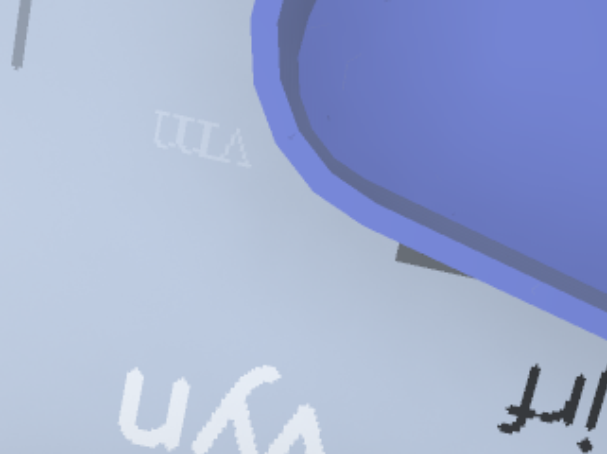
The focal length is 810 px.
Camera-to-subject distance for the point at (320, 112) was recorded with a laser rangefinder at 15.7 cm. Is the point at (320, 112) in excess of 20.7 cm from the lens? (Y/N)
N
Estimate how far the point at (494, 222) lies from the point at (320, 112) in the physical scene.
4 cm
